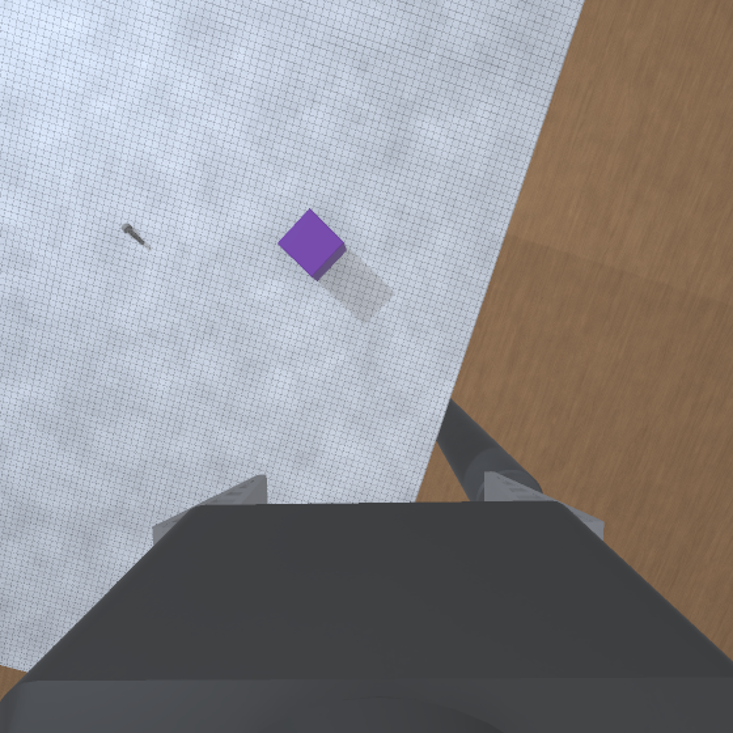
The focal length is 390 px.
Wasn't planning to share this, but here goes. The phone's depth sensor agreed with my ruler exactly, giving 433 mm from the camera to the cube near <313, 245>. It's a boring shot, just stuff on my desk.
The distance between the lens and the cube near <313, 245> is 433 mm.
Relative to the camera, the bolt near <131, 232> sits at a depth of 476 mm.
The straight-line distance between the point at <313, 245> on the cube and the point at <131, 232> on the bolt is 235 mm.
